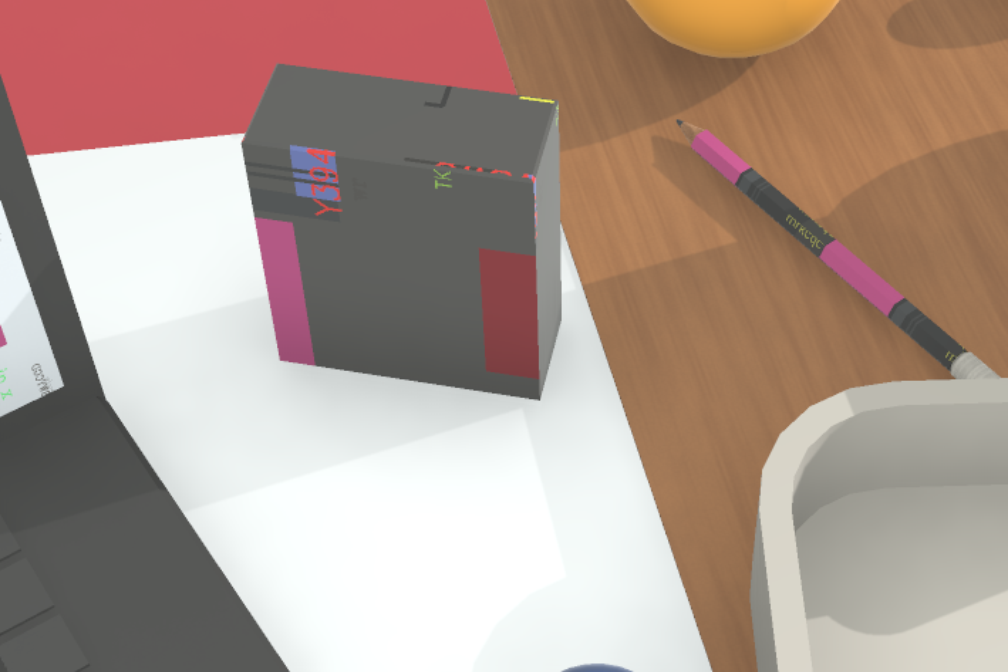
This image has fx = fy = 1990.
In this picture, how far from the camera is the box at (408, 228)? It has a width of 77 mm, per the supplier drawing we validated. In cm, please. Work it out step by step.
True size ≈ 7.7 cm (given)
Opposite edges: (253, 211), (559, 251)
Apparent size = √((559 - 253)² + (251 - 211)²) = 309 px
Depth = focal length × true size / apparent size = 1990 × 7.7 / 309 = 49.6 cm
